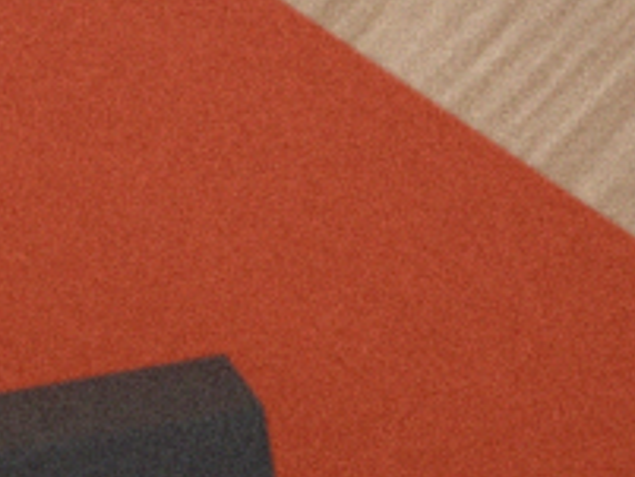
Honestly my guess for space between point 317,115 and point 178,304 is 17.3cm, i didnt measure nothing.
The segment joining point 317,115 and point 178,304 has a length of 5.3cm.
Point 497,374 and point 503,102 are 6.2cm apart.
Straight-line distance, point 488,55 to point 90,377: 11.6cm.
